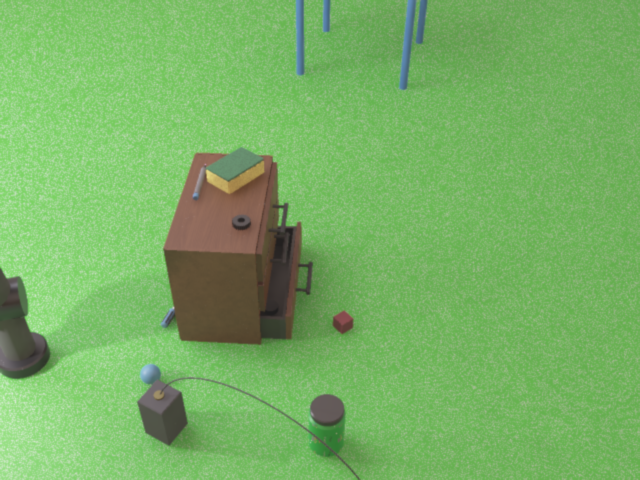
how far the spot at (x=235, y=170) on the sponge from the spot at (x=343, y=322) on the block Roughly 0.42 m.
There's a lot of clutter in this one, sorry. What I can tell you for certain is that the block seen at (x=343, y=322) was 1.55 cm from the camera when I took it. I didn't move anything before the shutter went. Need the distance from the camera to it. I think there's been a mix-up: it looks like 1.55 m, not 1.55 cm.
